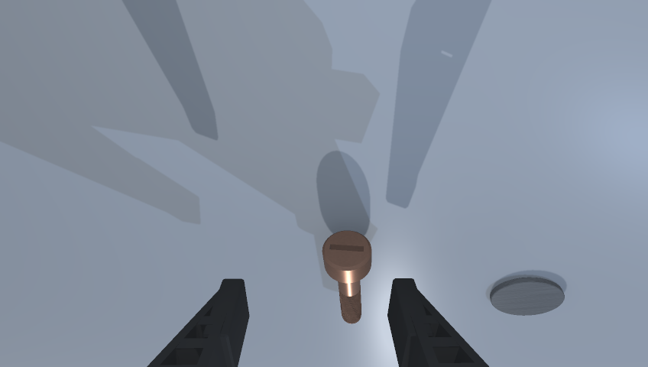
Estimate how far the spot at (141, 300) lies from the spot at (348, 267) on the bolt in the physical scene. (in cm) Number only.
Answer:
13.3
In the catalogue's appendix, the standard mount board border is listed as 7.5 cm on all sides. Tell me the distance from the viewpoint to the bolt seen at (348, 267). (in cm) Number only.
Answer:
9
